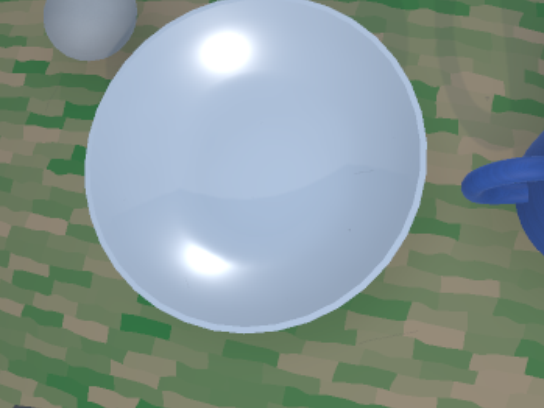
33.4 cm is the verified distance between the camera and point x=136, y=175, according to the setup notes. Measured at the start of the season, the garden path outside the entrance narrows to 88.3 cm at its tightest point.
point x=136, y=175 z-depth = 33.4 cm.
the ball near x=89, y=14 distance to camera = 32.2 cm.
